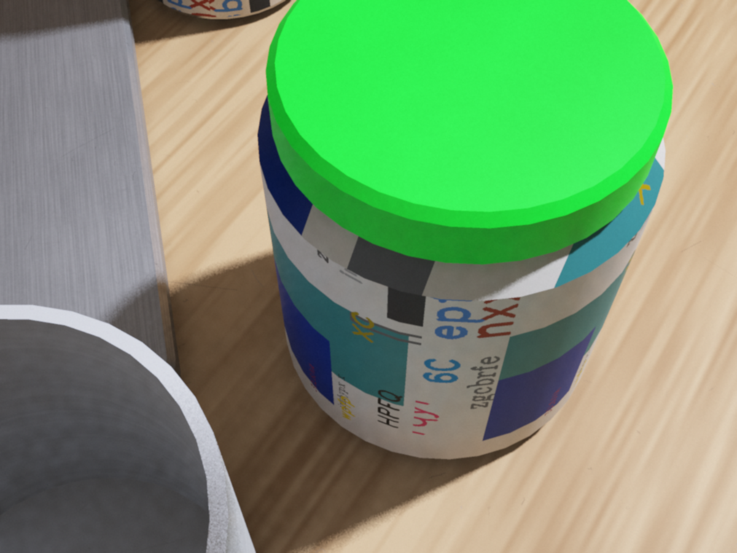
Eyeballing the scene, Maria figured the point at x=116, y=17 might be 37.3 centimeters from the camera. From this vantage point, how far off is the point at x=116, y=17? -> 31.5 centimeters
